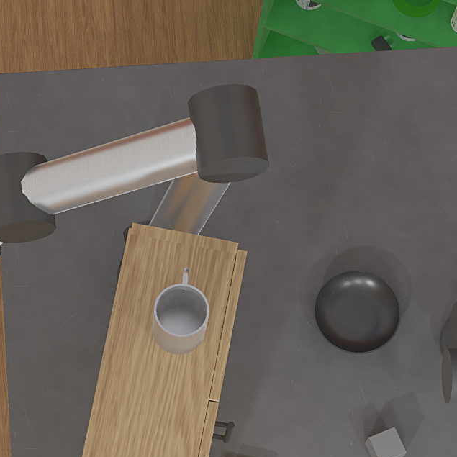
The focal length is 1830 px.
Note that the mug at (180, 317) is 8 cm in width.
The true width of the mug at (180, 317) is 8 cm.
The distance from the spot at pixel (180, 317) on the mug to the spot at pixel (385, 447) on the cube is 72 cm.
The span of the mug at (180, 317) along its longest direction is 12 cm.
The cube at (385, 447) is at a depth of 327 cm.
